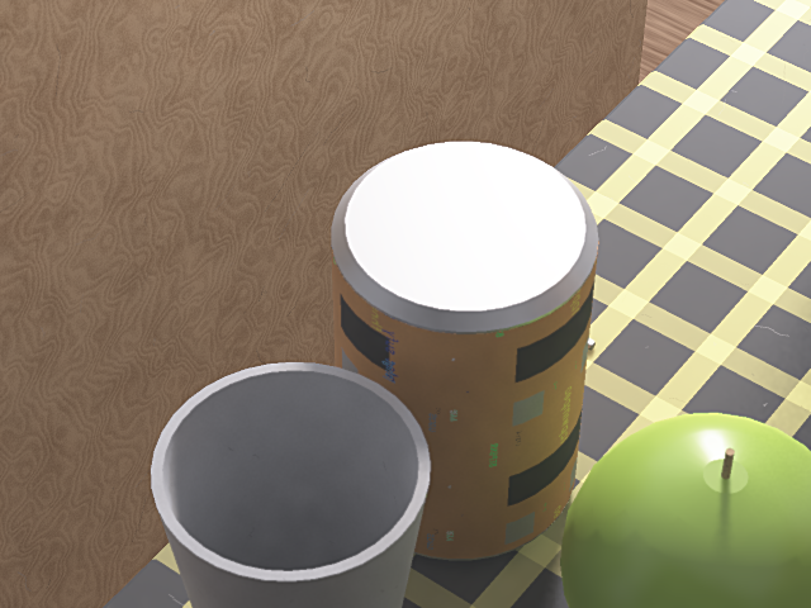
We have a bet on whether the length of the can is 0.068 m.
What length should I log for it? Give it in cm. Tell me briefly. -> Looks like 12.6 centimetres.
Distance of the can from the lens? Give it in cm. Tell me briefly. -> It's 56.3 centimetres away.
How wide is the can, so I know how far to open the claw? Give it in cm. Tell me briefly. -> Just about 7.2 centimetres.
